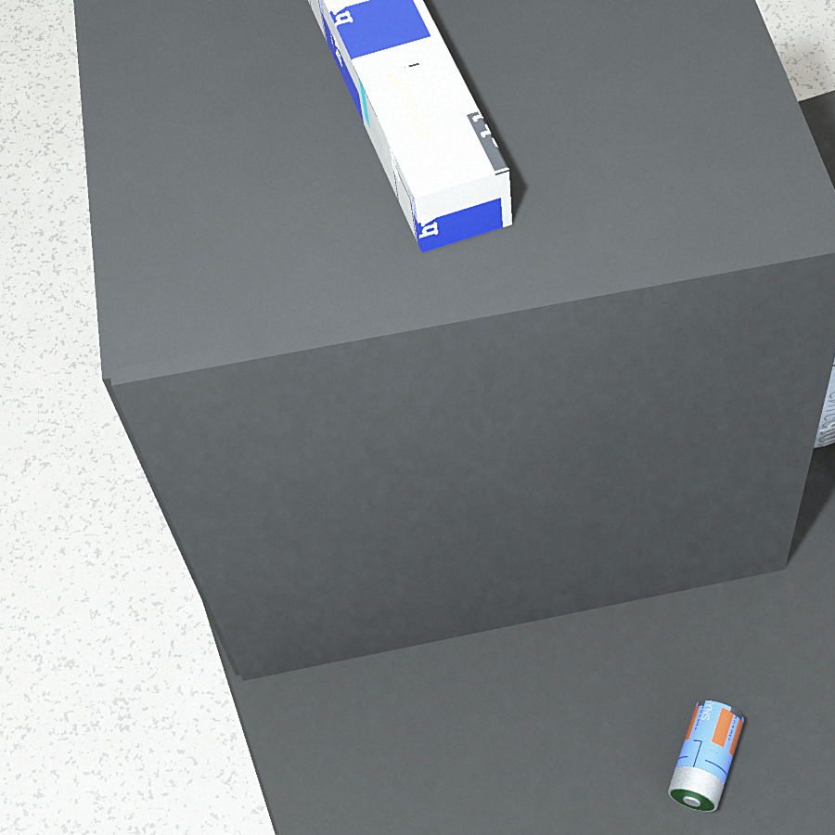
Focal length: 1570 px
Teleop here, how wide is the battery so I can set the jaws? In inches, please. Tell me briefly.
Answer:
Roughly 1 in.
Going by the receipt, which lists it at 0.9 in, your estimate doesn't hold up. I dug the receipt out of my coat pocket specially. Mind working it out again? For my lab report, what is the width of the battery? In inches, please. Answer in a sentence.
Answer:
It's 0.9 in, as stated.
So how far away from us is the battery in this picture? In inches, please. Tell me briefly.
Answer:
27.9 in from the camera.
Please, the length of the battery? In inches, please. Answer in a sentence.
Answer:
It's 1.9 in long.
